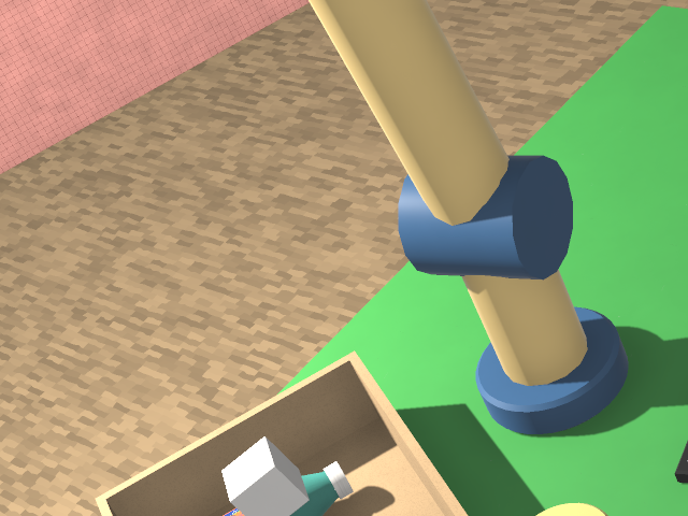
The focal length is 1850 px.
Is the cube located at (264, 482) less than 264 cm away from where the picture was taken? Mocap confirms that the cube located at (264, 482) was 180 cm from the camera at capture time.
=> Yes.
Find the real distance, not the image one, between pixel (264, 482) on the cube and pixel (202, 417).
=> 225 cm.
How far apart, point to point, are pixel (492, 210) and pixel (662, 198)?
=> 44 cm.
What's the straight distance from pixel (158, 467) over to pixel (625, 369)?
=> 50 cm.
